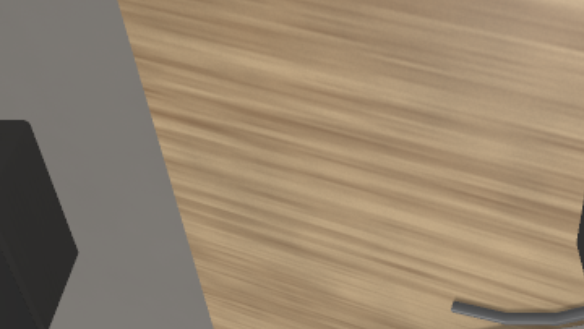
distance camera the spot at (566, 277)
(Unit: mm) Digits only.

261

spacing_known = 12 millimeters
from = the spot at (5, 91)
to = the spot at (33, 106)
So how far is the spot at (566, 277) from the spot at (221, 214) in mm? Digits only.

133

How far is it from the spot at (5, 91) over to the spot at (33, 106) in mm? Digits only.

12

